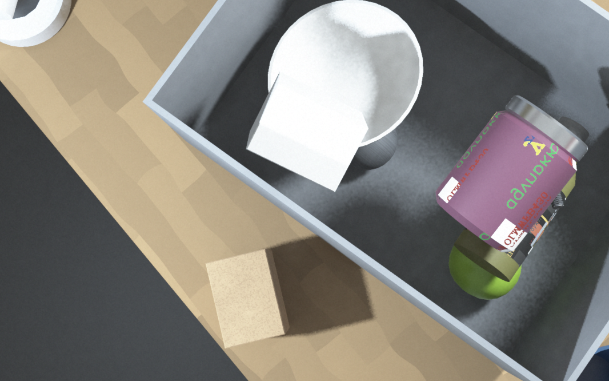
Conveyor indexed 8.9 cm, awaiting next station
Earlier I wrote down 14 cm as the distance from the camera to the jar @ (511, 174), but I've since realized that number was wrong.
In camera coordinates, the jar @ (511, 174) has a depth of 71.2 cm.
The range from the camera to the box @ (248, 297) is 81.9 cm.
